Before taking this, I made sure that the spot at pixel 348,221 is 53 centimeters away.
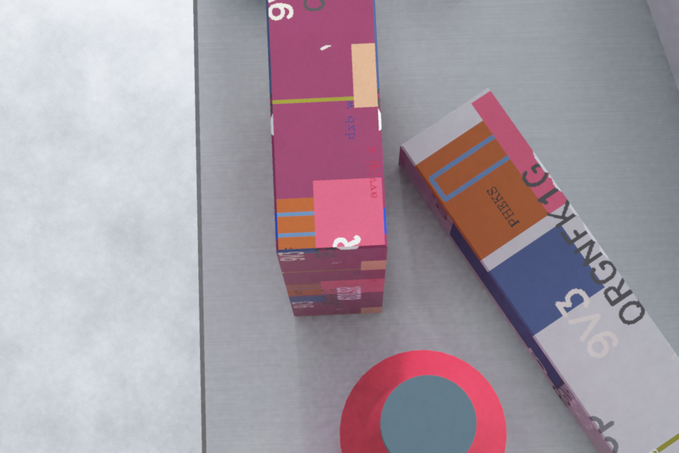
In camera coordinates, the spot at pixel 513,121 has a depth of 68.6 centimeters.
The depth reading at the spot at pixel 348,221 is 53 centimeters.
